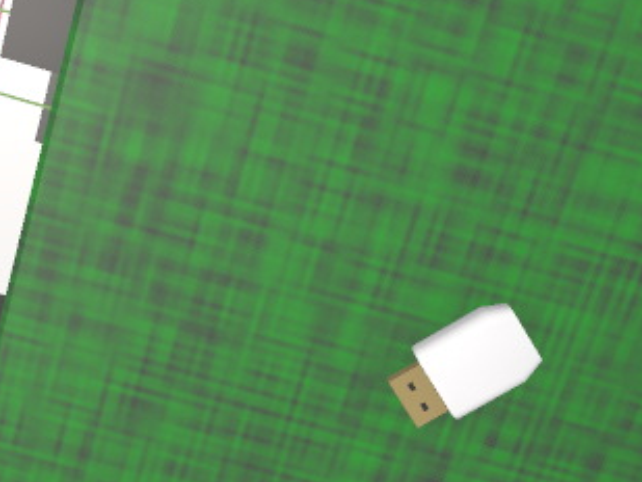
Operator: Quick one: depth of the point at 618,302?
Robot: Approx. 224 mm
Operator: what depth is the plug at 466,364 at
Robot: Approx. 216 mm
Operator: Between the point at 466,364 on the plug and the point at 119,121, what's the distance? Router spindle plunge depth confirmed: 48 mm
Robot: Approx. 101 mm
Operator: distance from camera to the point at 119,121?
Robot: Approx. 205 mm
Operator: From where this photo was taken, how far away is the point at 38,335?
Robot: Approx. 217 mm
